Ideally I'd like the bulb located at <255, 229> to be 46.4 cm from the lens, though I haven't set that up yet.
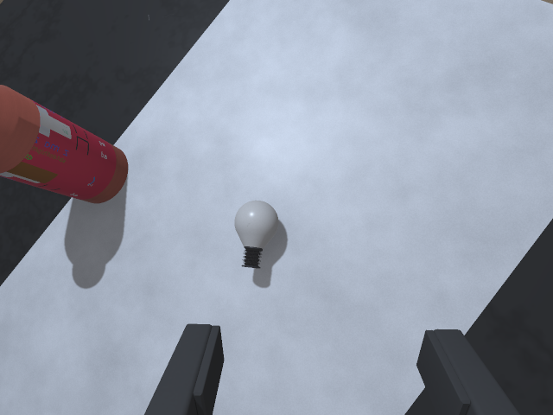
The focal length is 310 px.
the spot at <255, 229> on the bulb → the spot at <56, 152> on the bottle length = 15.1 cm
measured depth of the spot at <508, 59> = 22.2 cm
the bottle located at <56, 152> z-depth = 22 cm
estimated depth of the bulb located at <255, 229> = 21 cm
